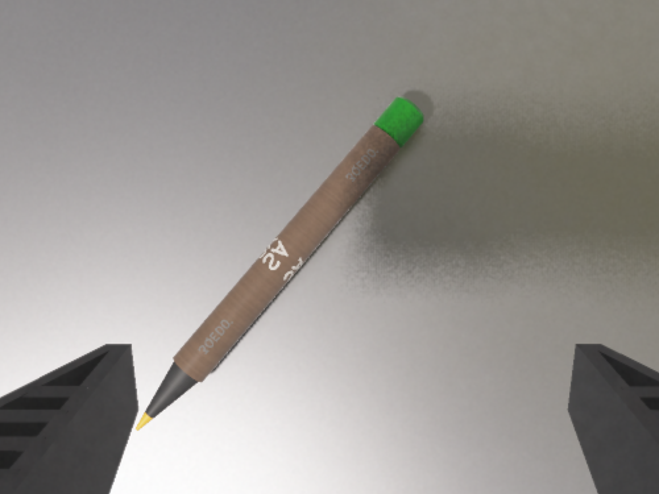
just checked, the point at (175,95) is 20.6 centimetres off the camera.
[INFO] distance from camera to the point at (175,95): 20.6 centimetres
